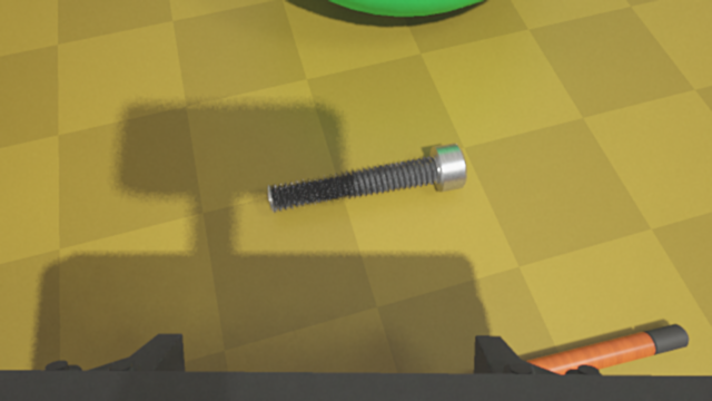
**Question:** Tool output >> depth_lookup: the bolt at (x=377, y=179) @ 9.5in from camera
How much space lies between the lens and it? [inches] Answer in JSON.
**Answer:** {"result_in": 9.5}

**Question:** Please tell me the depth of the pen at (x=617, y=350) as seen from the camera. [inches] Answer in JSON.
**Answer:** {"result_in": 8.2}

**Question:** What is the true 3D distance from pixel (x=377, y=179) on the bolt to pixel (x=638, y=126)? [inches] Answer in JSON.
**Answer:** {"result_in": 5.9}

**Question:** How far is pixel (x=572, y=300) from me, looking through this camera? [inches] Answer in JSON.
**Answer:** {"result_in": 9}

